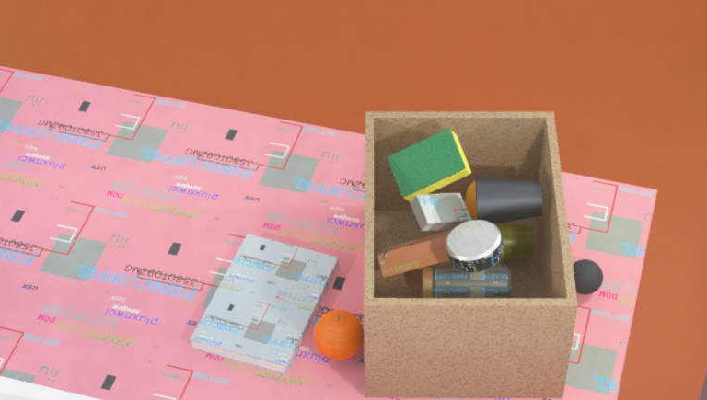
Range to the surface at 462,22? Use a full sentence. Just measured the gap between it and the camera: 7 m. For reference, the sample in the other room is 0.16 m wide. Along the camera's viewing axis, the surface at 462,22 is 7 m out.
